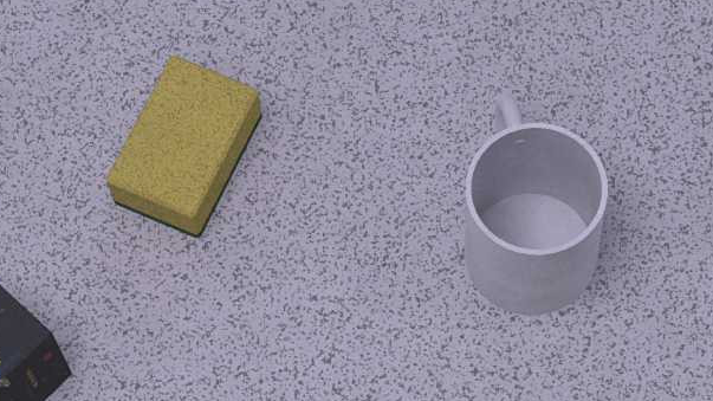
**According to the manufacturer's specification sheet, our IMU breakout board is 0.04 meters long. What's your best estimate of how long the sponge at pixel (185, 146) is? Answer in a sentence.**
The overall length of the sponge at pixel (185, 146) works out to 0.09 meters.

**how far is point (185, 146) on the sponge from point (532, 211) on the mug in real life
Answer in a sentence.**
The direct distance between point (532, 211) on the mug and point (185, 146) on the sponge works out to 0.21 meters.

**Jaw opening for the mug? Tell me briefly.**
The mug measures 0.08 meters across.

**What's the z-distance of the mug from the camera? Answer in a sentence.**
Along the camera's viewing axis, the mug is 1.41 meters out.

